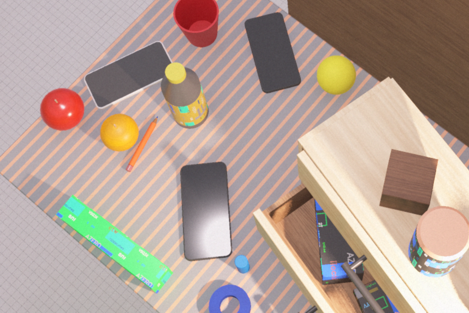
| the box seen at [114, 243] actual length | 20.2 cm |
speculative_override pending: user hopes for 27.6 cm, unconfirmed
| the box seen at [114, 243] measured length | 20.2 cm |
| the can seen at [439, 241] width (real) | 6.3 cm |
